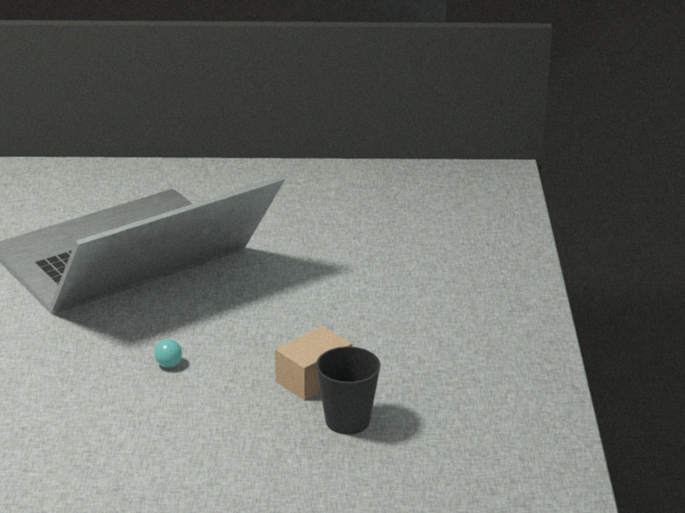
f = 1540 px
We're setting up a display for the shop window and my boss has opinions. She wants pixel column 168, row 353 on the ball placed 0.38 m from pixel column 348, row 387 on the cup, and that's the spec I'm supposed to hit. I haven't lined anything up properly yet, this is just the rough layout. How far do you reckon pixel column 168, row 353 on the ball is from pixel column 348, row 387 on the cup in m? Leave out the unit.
0.3
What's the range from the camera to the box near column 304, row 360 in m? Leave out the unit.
2.1
